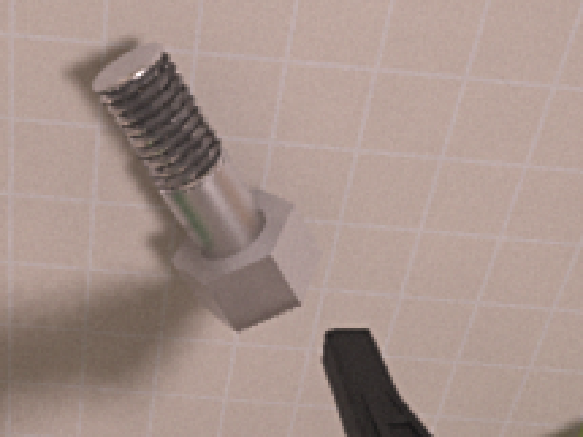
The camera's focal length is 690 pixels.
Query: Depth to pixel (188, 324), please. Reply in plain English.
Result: The range from the camera to pixel (188, 324) is 6.8in.
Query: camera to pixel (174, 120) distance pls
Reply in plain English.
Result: Measured from the camera, pixel (174, 120) is 4.9in away.
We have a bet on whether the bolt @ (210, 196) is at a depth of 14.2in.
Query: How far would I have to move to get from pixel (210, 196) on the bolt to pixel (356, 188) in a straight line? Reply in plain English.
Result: Straight-line distance, pixel (210, 196) on the bolt to pixel (356, 188): 1.6in.
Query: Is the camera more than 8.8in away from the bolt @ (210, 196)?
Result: no
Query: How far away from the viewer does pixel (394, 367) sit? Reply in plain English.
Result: In camera coordinates, pixel (394, 367) has a depth of 7.5in.
